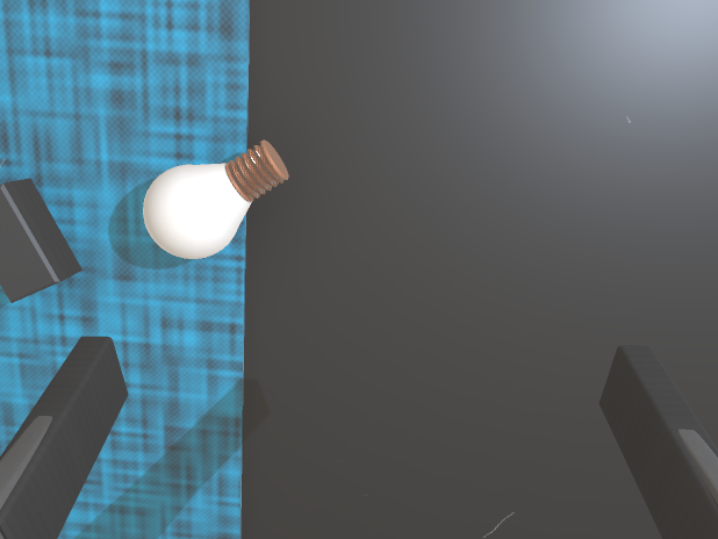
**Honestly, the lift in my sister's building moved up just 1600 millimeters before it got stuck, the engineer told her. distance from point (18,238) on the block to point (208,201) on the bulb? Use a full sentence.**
Between point (18,238) on the block and point (208,201) on the bulb, the distance is 81 millimeters.

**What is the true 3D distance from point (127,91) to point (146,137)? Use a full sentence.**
The segment joining point (127,91) and point (146,137) has a length of 19 millimeters.

